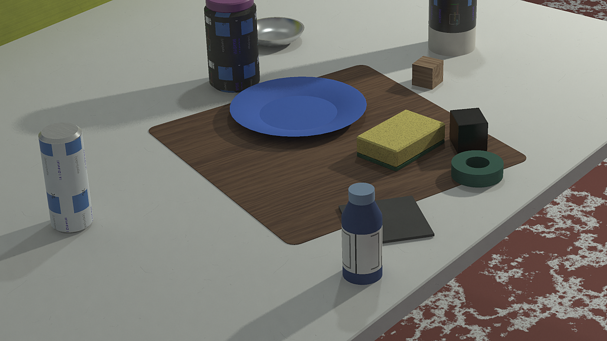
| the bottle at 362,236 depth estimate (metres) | 1.5 |
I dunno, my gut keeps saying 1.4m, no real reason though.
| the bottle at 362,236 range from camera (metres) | 1.5 |
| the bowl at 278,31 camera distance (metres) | 2.19 |
